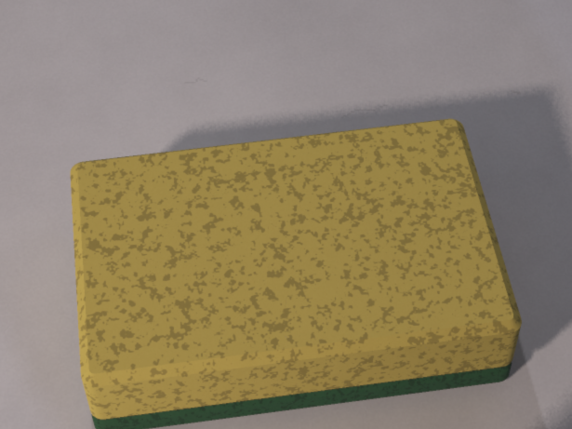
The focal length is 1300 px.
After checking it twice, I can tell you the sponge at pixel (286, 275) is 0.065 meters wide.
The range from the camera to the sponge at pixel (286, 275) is 0.29 meters.
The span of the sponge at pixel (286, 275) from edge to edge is 0.065 meters.
